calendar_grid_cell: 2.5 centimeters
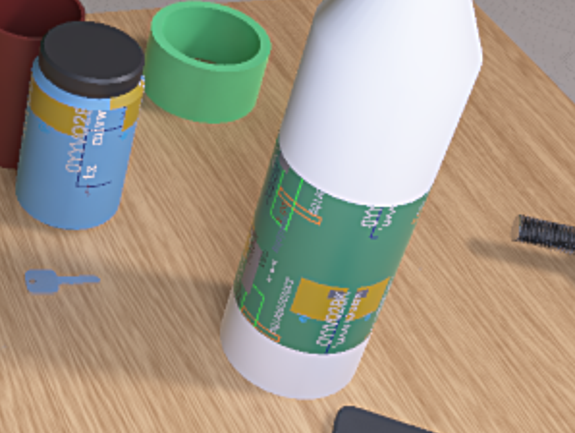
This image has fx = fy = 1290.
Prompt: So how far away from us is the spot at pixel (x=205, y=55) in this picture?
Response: 101.8 centimeters

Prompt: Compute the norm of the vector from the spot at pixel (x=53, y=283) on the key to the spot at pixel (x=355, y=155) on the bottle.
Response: 23.6 centimeters

